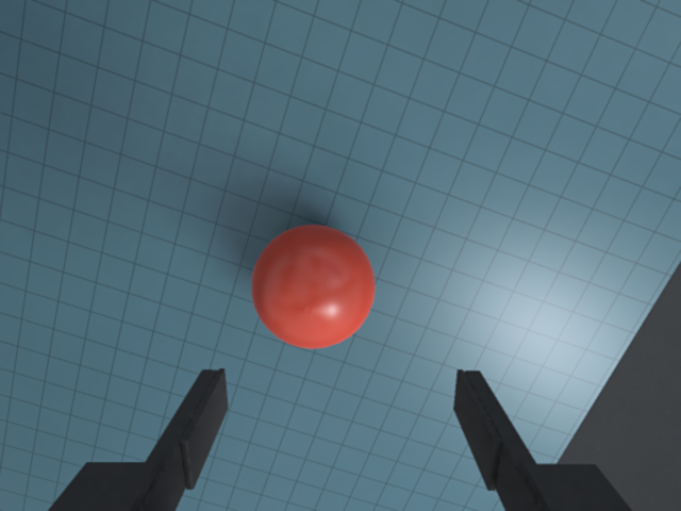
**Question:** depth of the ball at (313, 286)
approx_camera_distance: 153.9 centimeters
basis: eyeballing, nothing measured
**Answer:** 15.2 centimeters

